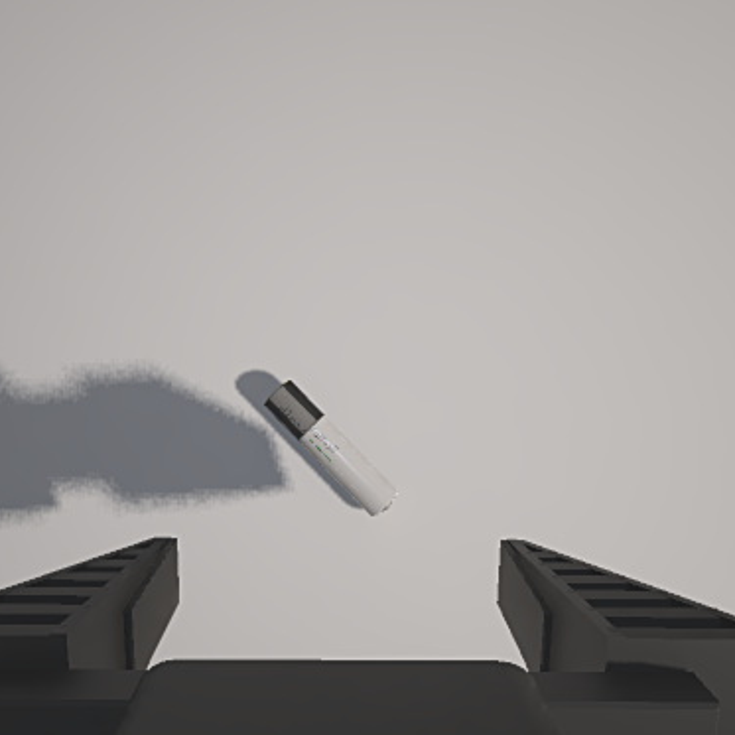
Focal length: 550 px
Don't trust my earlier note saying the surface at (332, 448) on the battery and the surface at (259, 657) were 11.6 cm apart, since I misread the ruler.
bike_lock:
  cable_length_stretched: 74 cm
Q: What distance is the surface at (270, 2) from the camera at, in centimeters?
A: 19.1
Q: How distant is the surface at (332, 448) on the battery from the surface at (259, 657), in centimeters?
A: 5.8
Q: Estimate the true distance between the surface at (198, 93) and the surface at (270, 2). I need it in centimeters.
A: 4.7
